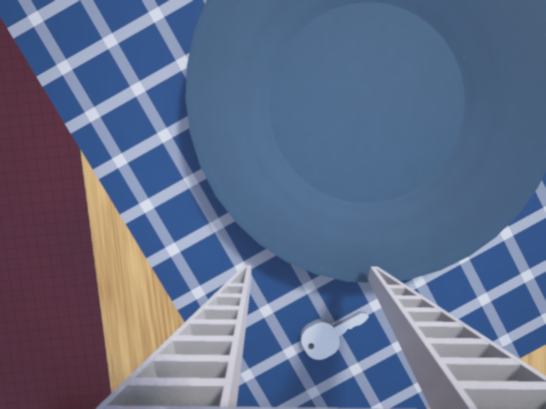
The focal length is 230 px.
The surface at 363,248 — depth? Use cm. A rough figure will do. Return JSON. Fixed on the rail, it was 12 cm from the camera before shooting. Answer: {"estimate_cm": 12}
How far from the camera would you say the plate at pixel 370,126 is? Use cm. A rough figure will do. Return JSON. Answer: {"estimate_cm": 12}
